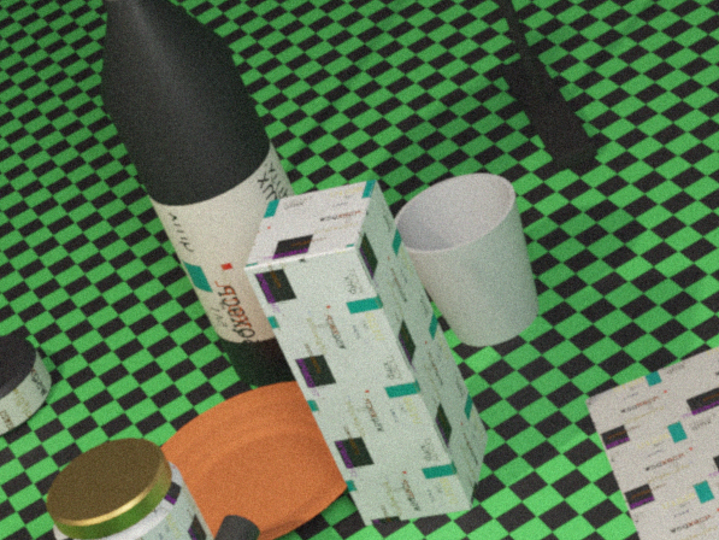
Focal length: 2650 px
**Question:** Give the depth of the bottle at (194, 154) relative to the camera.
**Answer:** 1.69 meters

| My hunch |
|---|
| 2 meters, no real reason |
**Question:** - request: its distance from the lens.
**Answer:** 1.69 meters

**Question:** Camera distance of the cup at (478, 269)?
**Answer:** 1.7 meters

